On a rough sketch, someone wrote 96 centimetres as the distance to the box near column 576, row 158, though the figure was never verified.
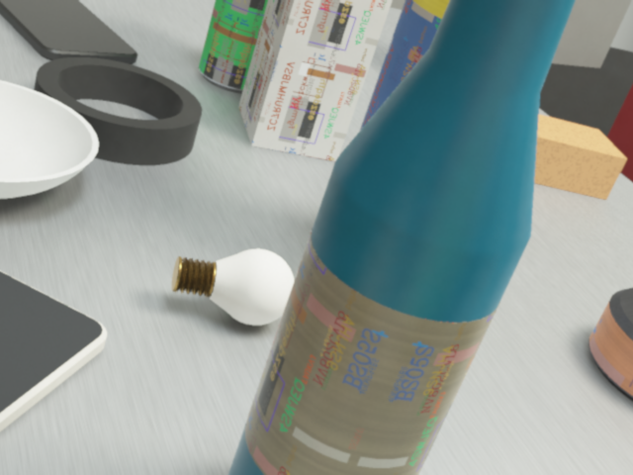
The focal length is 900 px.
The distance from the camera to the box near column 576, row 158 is 70 centimetres.
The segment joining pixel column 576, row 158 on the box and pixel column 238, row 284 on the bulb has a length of 39 centimetres.
